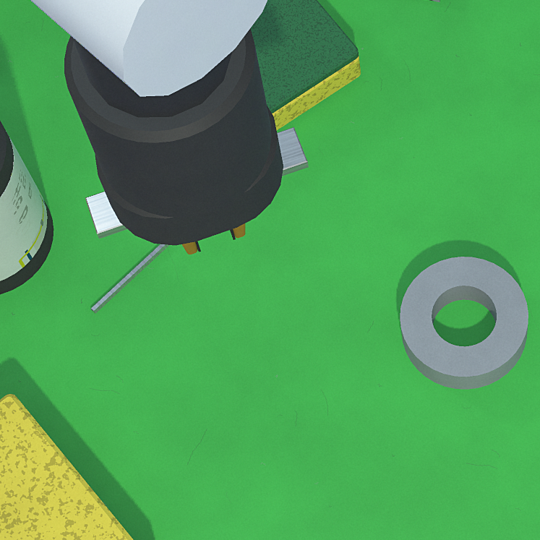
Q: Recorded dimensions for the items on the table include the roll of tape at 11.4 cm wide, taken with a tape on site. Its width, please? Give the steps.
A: Physical size ≈ 11.4 cm (your figure)
Answer: 11.4 cm
